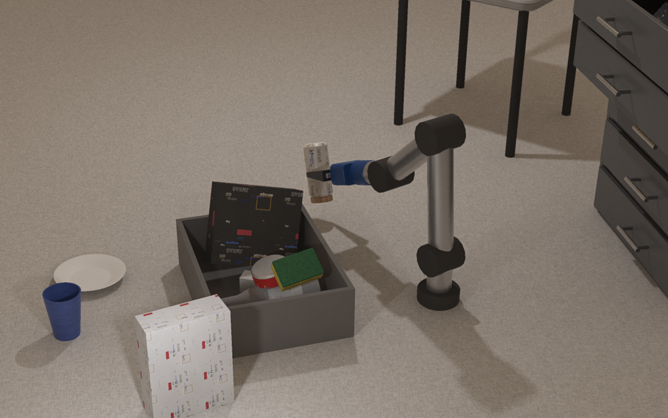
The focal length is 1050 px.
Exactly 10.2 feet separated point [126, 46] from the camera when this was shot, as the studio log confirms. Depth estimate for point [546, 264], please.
6.7 feet.
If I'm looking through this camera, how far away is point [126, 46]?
10.2 feet.
